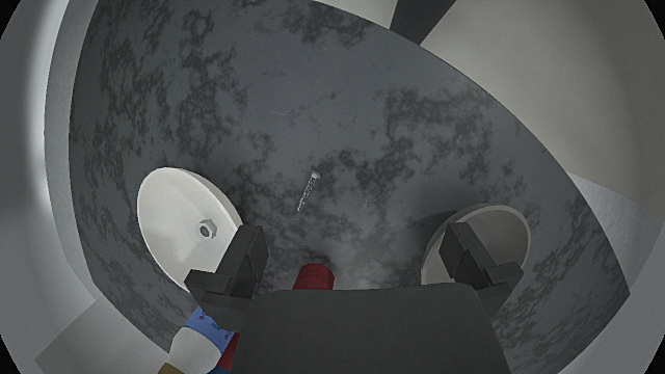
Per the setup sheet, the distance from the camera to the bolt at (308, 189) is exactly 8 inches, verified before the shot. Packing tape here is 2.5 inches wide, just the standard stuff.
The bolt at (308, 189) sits 8 inches from the camera.
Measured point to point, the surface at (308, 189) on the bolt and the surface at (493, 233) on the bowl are 8 inches apart.
